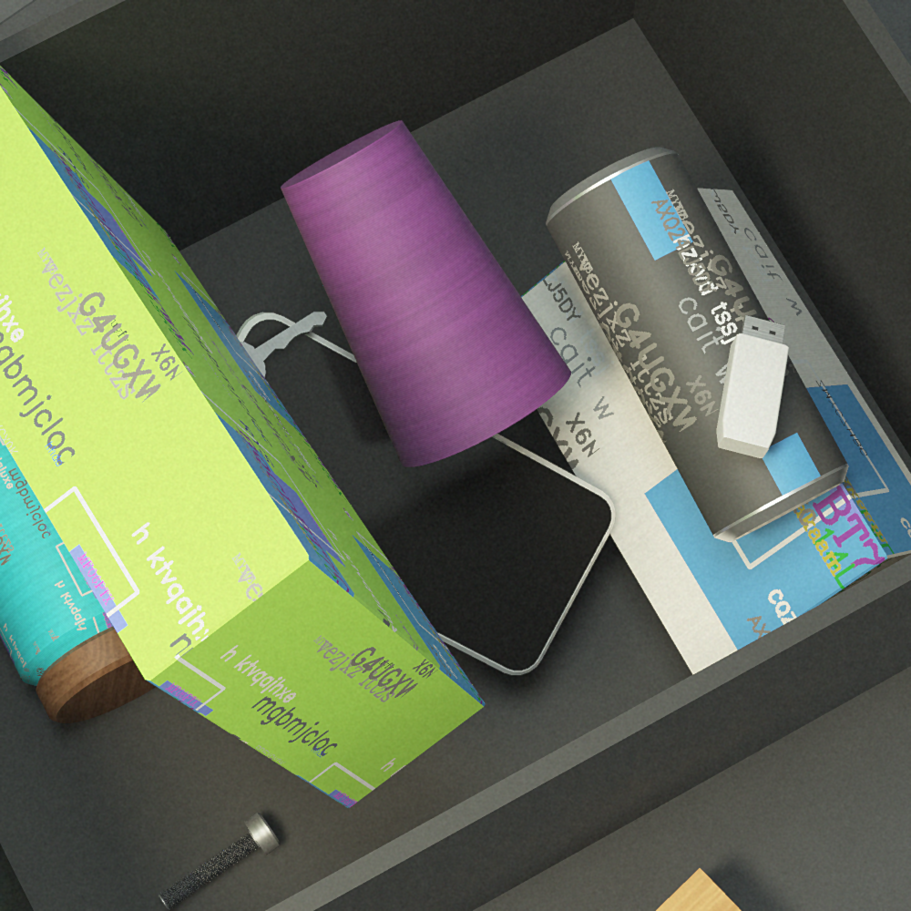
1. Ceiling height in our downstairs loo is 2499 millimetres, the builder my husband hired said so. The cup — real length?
Around 111 millimetres long.
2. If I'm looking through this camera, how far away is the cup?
Looks like 860 millimetres.
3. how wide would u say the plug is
20 millimetres or so.
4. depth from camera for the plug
Somewhere near 855 millimetres.
